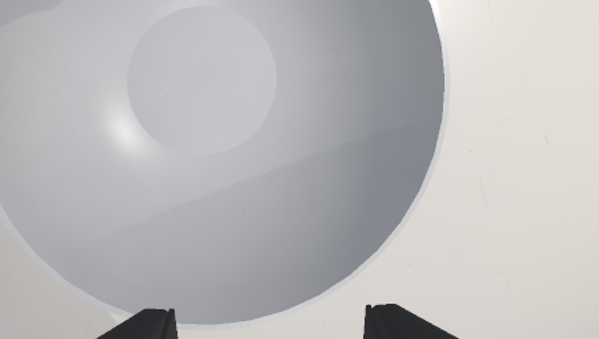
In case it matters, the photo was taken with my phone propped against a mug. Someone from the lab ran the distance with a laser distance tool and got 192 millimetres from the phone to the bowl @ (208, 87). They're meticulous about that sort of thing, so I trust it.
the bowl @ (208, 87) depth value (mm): 192
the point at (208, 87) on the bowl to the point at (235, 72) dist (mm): 12
